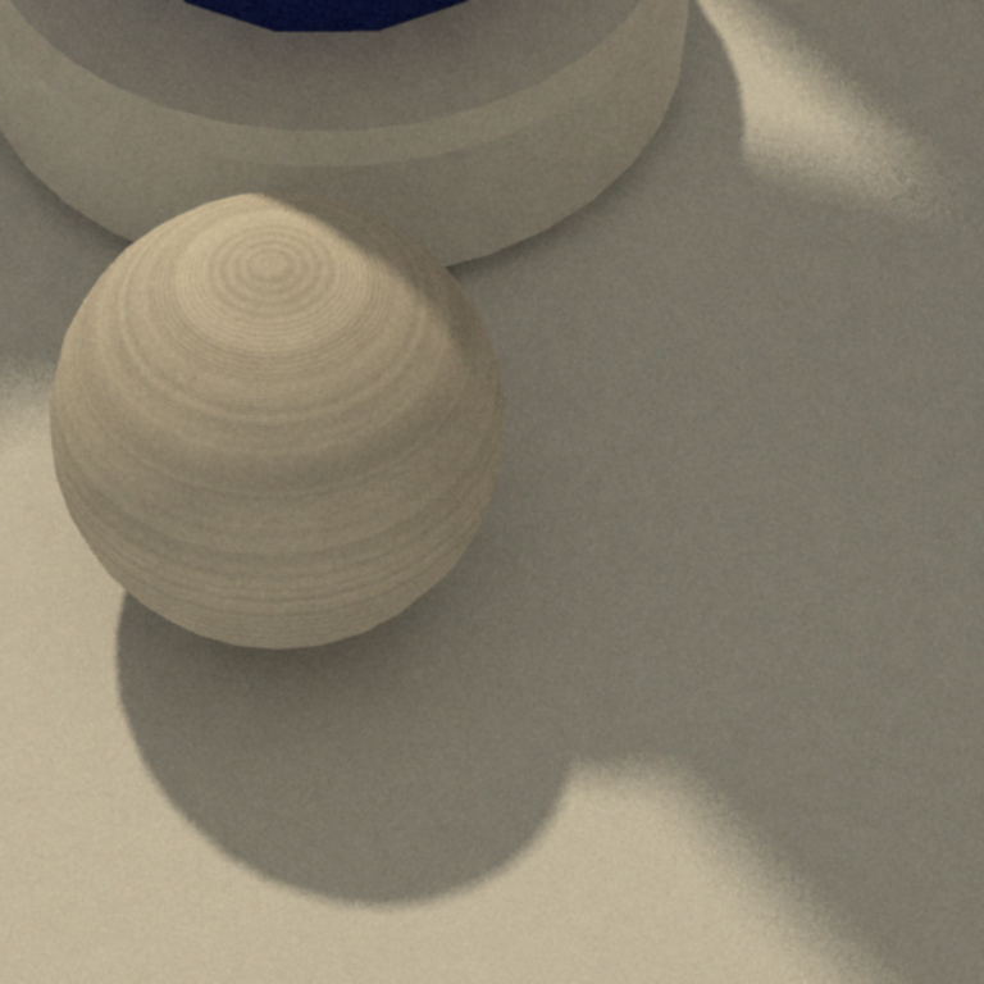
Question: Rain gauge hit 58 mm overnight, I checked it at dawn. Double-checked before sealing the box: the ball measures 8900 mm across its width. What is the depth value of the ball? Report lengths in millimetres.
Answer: I'd estimate 359 mm.

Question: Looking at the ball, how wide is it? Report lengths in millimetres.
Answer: I think there's been a mix-up: it looks like 65 mm, not 8900 mm.

